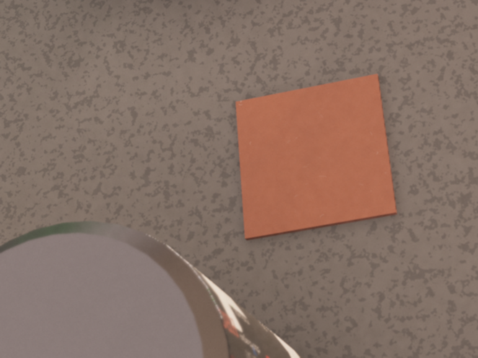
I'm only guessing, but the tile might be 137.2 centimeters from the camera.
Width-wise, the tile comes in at 4.8 centimeters.
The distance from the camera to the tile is 33.8 centimeters.
